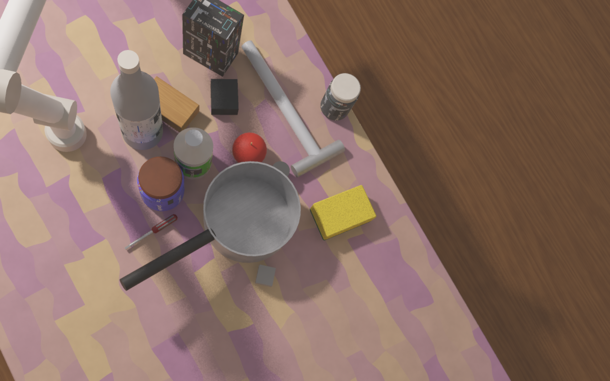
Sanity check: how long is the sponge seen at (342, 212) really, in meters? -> 0.111 m.
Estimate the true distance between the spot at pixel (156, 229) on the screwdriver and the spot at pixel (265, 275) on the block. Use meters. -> 0.216 m.
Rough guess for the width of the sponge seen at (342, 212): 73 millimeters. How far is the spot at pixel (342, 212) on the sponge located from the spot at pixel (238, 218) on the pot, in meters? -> 0.196 m.
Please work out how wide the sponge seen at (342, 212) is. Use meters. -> 0.071 m.
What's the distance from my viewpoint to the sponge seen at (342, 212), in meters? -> 1.191 m.
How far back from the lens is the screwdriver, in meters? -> 1.15 m.
